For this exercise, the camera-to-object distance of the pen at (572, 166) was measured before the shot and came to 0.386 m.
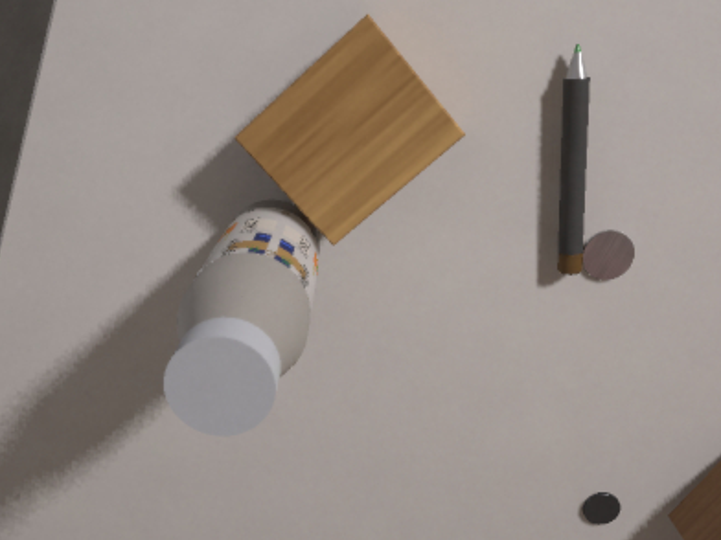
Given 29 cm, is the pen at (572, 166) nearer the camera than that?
No.
